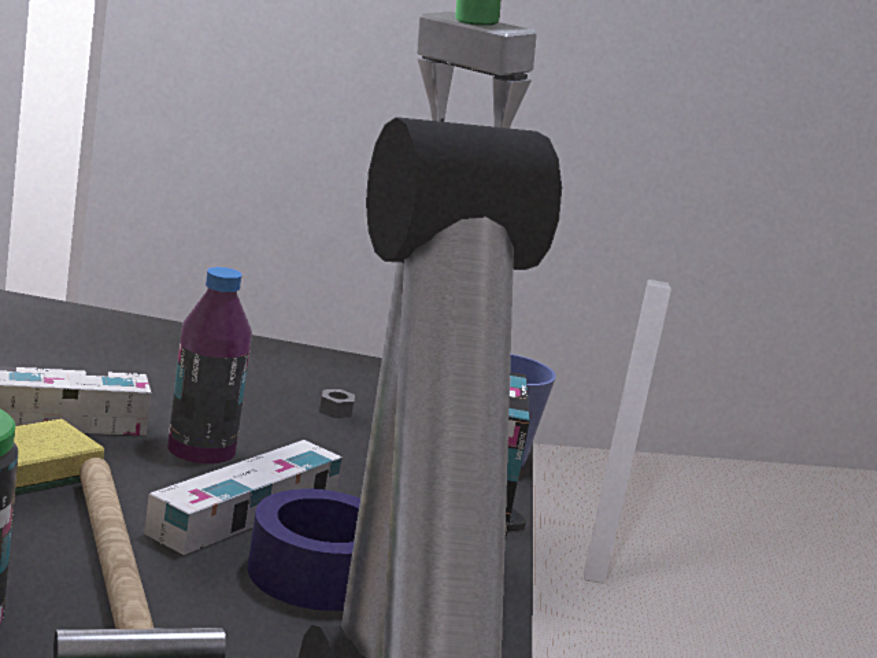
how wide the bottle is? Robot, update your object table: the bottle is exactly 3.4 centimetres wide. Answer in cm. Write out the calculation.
Physical size = 3.4 cm (given)
There's nothing to calculate: the width is 3.4 cm.
